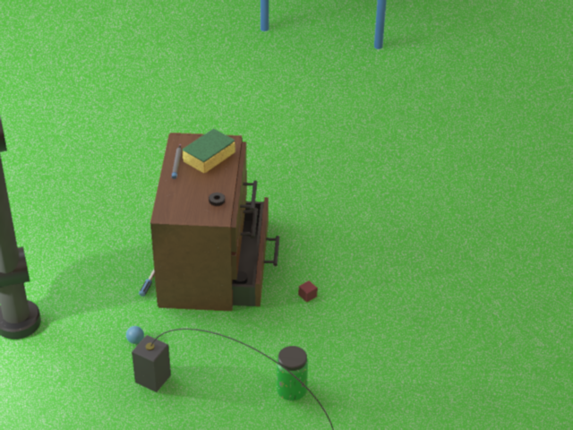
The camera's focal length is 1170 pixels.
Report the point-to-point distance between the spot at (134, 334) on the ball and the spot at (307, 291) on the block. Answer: From the spot at (134, 334) on the ball to the spot at (307, 291) on the block it is 0.44 meters.
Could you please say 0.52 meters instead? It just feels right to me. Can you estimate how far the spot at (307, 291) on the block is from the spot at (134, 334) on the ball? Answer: The spot at (134, 334) on the ball and the spot at (307, 291) on the block are 0.44 meters apart.
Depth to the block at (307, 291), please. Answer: The depth of the block at (307, 291) is 2.87 meters.
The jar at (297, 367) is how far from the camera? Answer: Seen from the camera, the jar at (297, 367) lies at a depth of 2.58 meters.
